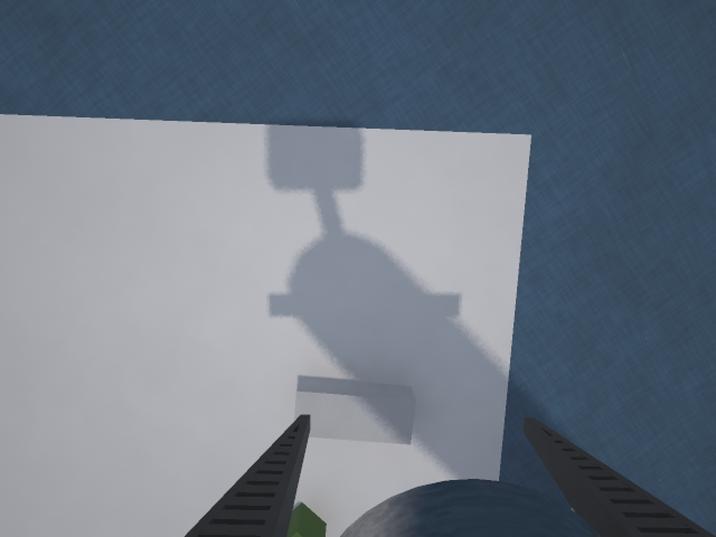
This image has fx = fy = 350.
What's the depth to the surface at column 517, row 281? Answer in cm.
28.6 cm
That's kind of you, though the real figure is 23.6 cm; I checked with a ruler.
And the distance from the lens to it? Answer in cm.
23.6 cm
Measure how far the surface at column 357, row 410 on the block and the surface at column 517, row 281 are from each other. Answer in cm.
13.4 cm
